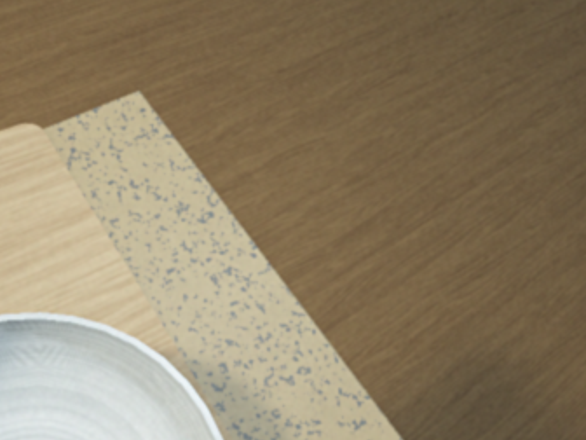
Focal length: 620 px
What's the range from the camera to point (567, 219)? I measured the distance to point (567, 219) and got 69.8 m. It looks closer to 69.8 inches, so I'd double-check that 69.8 m.
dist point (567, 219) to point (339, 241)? 26.8 inches
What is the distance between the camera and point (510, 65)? 79.4 inches
